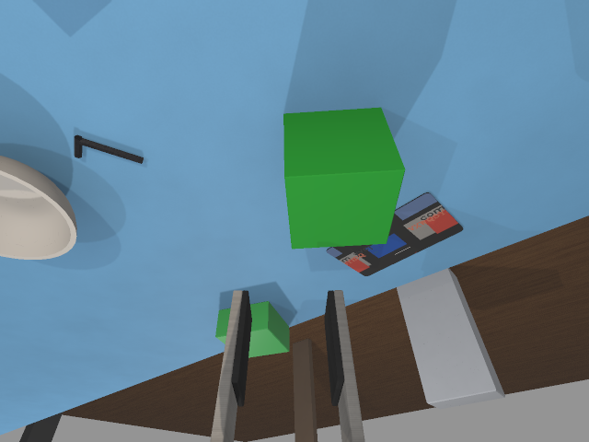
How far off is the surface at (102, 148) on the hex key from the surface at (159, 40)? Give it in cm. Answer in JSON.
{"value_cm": 6.8}
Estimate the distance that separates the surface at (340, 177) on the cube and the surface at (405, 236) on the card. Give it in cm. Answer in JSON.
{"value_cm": 12.7}
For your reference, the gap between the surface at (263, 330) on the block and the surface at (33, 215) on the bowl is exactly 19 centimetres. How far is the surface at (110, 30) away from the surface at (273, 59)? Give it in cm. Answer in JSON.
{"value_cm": 6.7}
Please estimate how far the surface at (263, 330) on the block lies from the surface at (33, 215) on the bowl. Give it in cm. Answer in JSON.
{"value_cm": 19}
